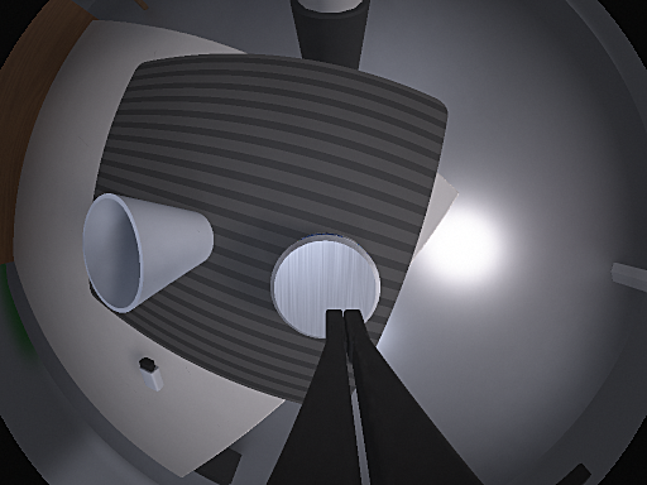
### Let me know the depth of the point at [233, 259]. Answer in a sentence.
The point at [233, 259] is at a depth of 0.202 m.

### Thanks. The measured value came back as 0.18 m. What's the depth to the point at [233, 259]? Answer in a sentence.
The point at [233, 259] is at a depth of 0.18 m.

